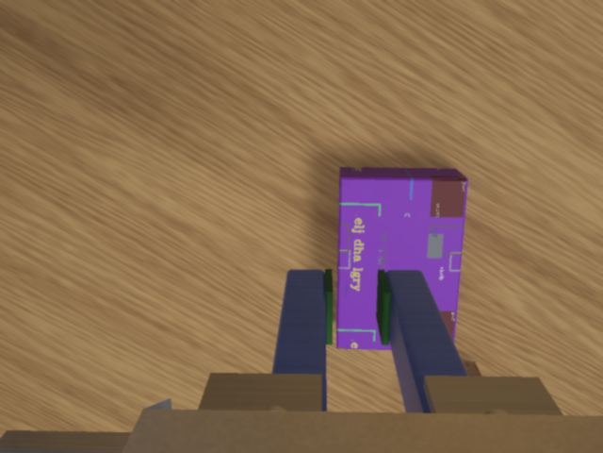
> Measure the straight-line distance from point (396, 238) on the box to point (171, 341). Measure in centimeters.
about 13.7 centimeters
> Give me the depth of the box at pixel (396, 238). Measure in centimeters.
about 26.1 centimeters
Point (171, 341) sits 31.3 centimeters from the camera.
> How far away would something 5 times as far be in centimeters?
156.5 centimeters
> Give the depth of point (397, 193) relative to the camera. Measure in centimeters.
about 25.5 centimeters
